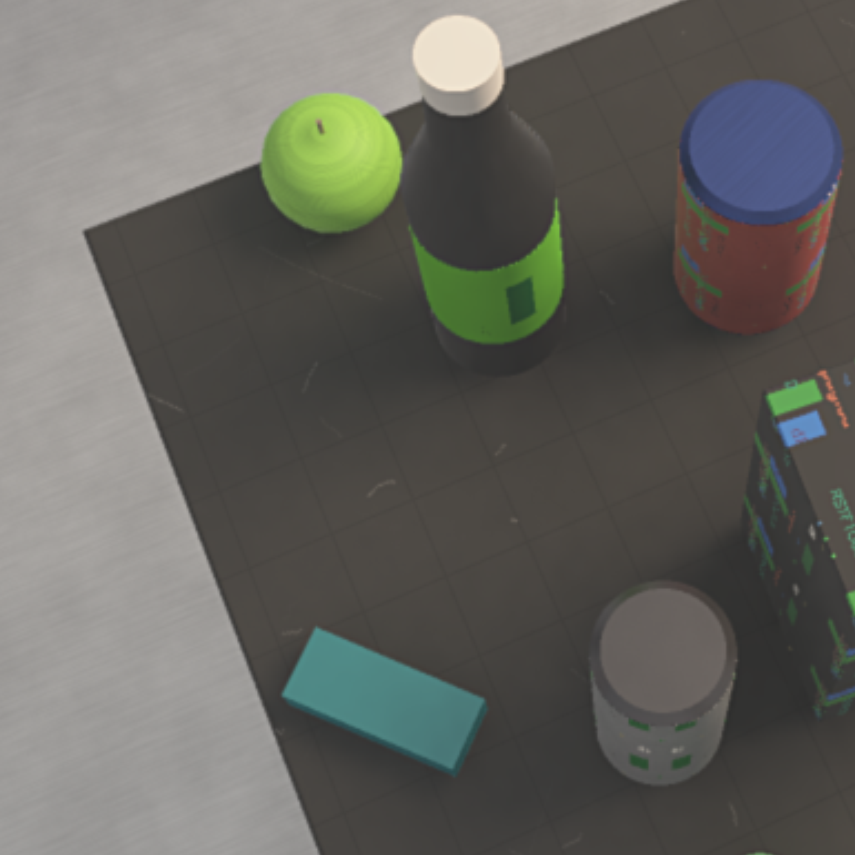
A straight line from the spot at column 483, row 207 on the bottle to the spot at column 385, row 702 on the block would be 8.5 inches long.
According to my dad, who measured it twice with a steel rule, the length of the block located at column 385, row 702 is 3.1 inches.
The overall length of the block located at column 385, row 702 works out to 3.1 inches.
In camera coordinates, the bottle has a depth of 28.7 inches.
